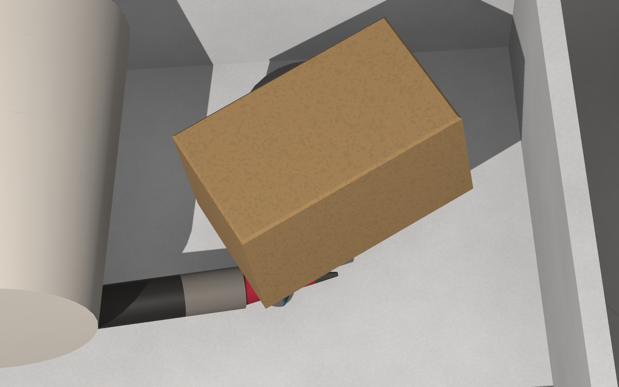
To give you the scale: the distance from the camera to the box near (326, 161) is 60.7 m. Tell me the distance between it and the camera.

Roughly 60.7 cm. The 60.7 m figure must have the wrong number or unit.

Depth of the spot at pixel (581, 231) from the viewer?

approximately 60.6 cm

